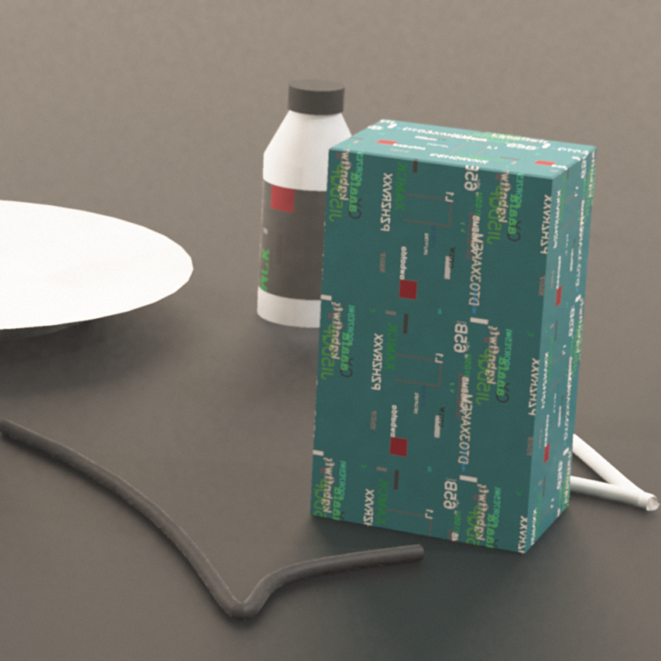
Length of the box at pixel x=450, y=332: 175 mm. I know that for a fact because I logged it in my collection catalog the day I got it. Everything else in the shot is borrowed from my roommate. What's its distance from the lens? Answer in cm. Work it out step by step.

Actual span ≈ 17.5 cm (from the question)
Edge pixels: (431, 537), (464, 130)
Apparent span = √((464 − 431)² + (537 − 130)²) = 408 px
Focal length ≈ 2770 px
Depth = focal length × actual span / apparent span = 2770 × 17.5 / 408 = 118.8 cm
